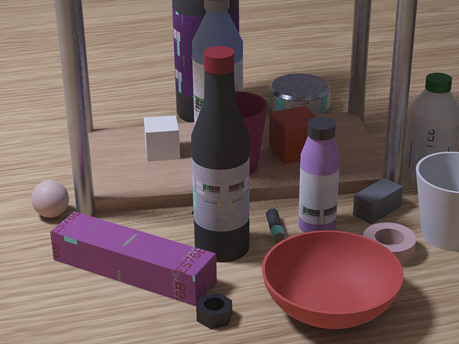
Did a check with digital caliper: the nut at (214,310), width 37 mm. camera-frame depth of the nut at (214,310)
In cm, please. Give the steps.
Real size ≈ 3.7 cm (from the question)
Edges: (196, 311), (231, 310)
Size in the image = √((231 - 196)² + (311 - 310)²) = 35 px
Focal length ≈ 970 px
Distance from the camera = focal length · real size / size in the image = 970 · 3.7 / 35 = 102.5 cm
